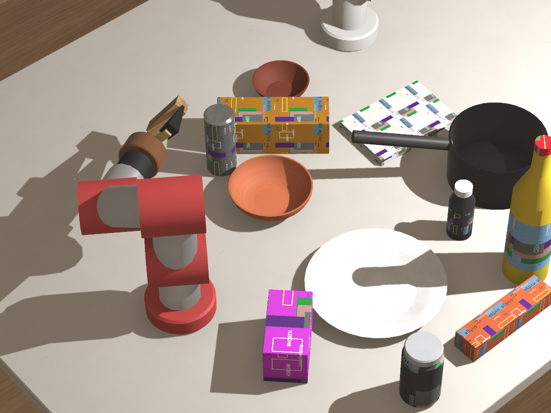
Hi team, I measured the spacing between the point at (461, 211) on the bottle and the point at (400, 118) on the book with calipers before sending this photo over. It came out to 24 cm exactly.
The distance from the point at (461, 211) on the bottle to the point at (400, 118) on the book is 24 cm.
